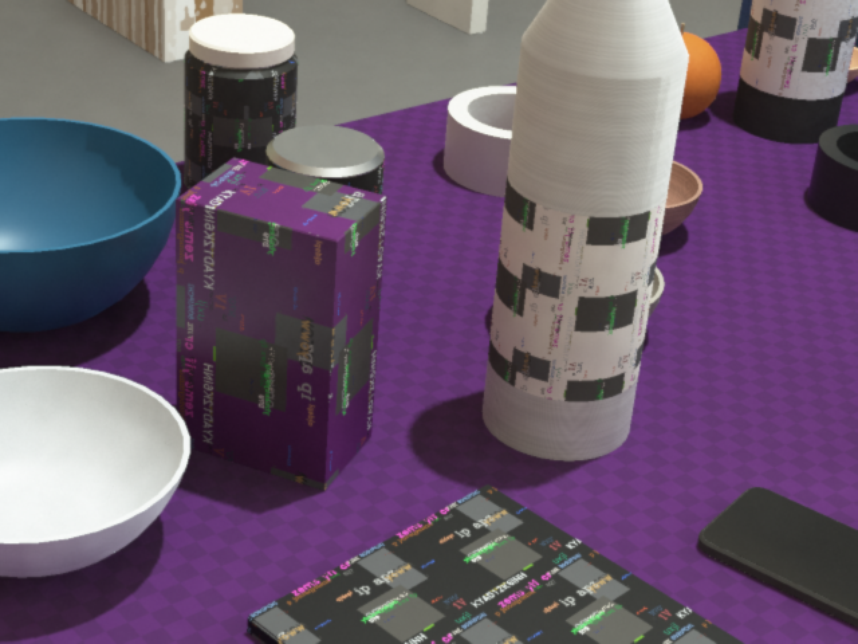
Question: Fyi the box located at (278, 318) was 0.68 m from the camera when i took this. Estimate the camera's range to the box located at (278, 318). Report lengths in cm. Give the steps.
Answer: Depth = 68.0 cm, as given
No estimate is needed, so the answer is 68.0 cm.
